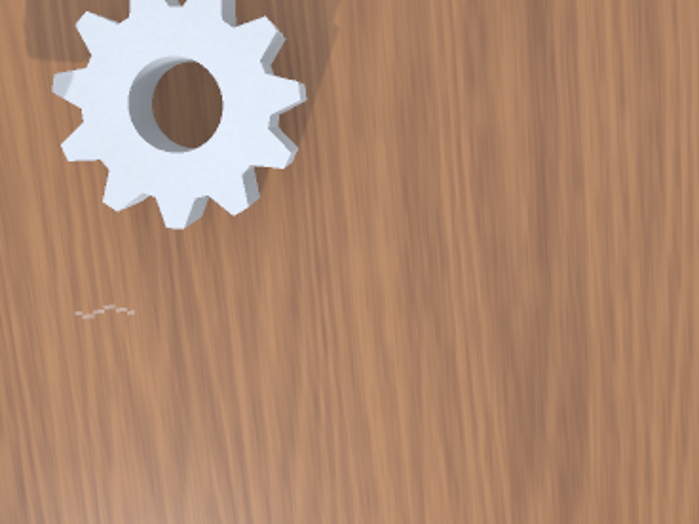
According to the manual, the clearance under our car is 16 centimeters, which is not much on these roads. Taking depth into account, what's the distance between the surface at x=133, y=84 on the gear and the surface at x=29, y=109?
2.4 centimeters.

